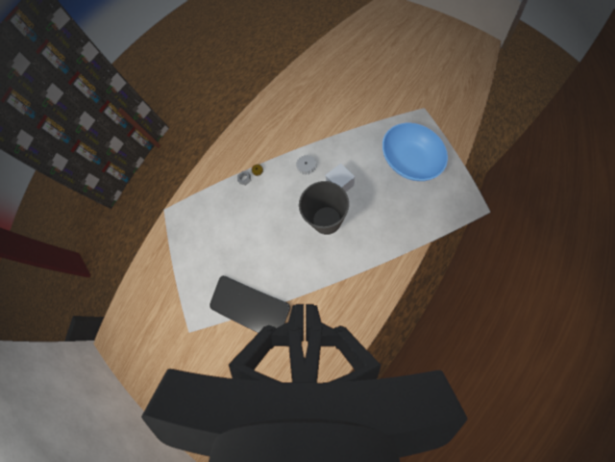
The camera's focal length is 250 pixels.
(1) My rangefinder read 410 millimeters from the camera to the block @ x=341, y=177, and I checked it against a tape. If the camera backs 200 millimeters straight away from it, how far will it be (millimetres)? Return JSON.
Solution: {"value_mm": 610}
